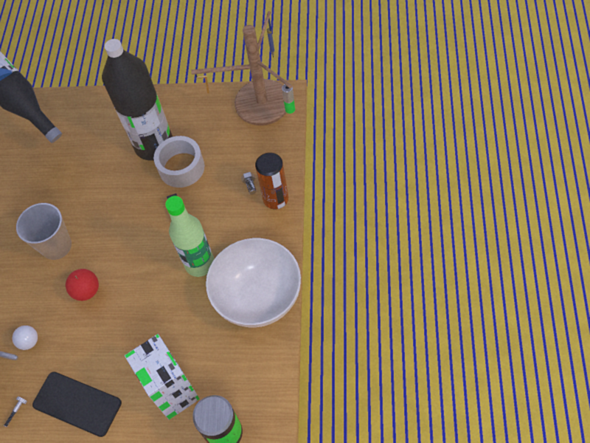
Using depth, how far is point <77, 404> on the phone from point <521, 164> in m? 1.5 metres
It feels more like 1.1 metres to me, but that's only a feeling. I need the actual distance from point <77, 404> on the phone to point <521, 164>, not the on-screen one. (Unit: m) 1.5 metres
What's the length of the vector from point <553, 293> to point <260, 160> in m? 1 metre
